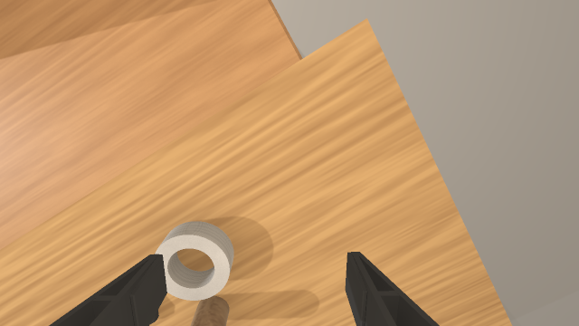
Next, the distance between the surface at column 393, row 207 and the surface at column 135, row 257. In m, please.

Approx. 0.195 m.

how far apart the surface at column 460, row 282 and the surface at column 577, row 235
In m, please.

Approx. 1.441 m.

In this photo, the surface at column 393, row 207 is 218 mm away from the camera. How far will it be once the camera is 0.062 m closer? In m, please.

0.156 m.

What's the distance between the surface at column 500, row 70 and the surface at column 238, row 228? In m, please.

Approx. 1.188 m.

